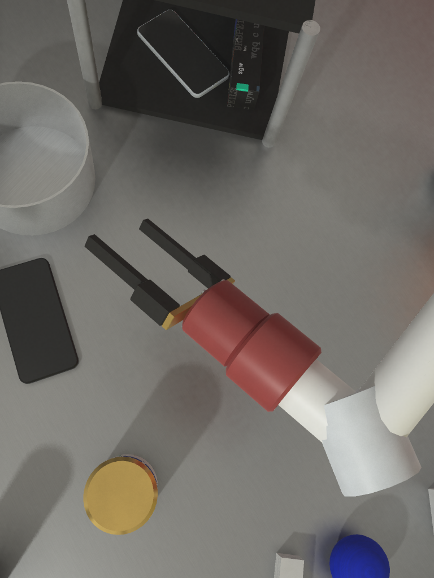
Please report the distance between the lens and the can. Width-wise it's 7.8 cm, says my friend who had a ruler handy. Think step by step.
Actual size ≈ 7.8 cm (as stated)
Edges: (83, 494), (157, 494)
Size in the image = 157 − 83 = 74 px
Focal length ≈ 540 px
Depth = focal length × actual size ÷ size in the image = 540 × 7.8 ÷ 74 = 56.9 cm
